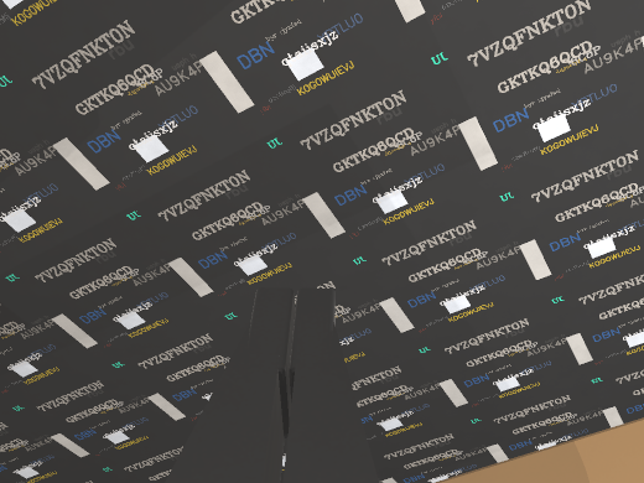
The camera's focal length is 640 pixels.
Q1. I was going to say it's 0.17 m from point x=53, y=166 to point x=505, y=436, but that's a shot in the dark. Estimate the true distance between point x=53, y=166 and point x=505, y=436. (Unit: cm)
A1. The 3D distance between point x=53, y=166 and point x=505, y=436 comes to 122.7 cm.

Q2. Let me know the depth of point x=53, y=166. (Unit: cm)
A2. The range from the camera to point x=53, y=166 is 110.8 cm.

